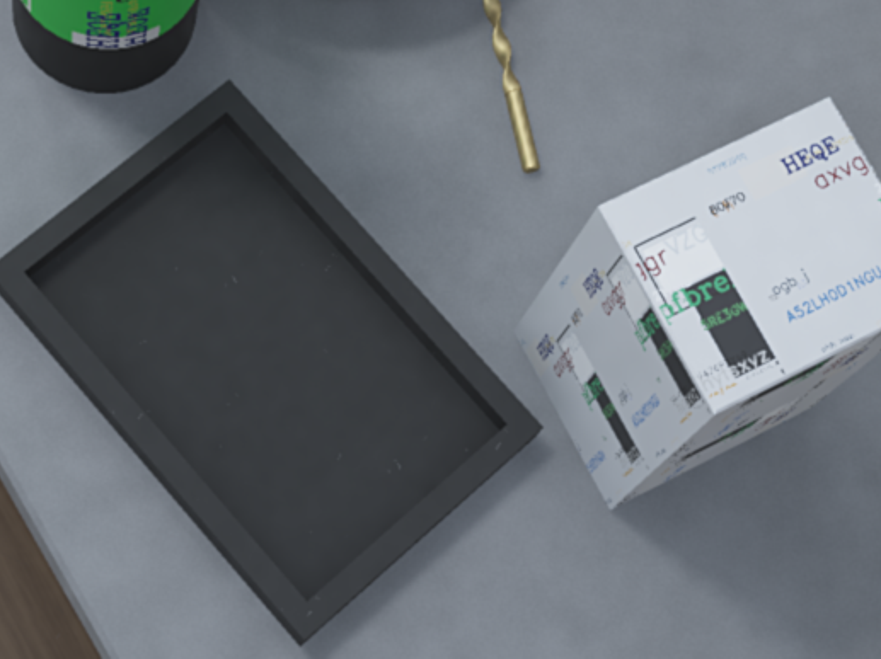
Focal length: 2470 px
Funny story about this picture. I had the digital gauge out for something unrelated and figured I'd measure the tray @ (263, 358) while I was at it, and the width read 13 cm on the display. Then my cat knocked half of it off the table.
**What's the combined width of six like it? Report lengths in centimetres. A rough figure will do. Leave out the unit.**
78

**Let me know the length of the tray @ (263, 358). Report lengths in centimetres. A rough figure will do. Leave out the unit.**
19

